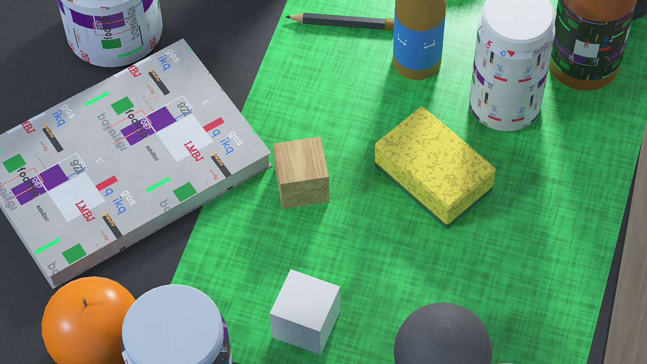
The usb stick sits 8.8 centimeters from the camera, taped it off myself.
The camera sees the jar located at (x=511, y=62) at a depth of 121.5 centimeters.
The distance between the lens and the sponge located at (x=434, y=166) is 124.8 centimeters.
